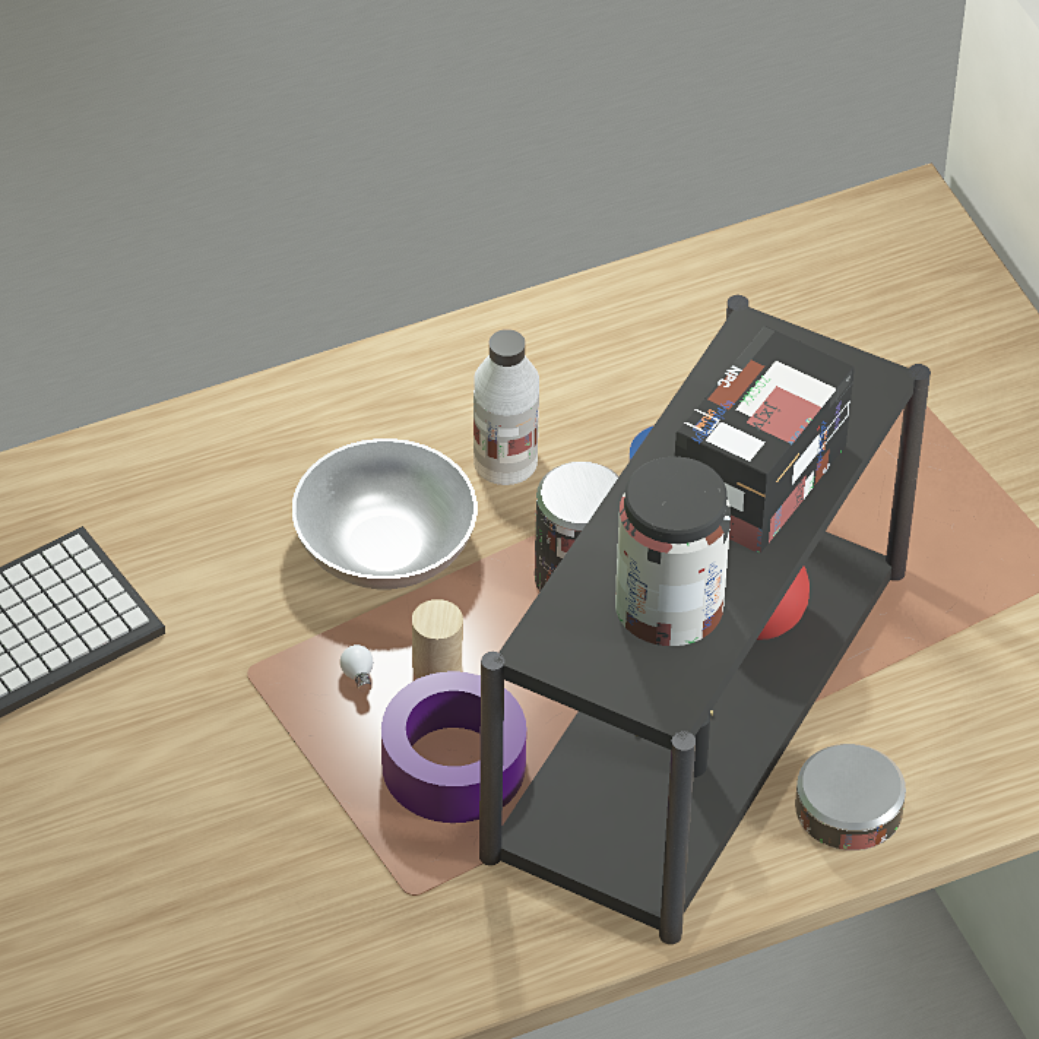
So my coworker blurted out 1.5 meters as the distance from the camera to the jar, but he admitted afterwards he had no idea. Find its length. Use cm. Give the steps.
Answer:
Depth: about 315.3 cm
Endpoints: (668, 645), (677, 458)
Size in pixels = sqrt((677 - 668)^2 + (645 - 458)^2) = 187 px
Focal length: about 4300 px
Real size = depth * size in pixels / focal length = 315.3 * 187 / 4300 = 13.7 cm
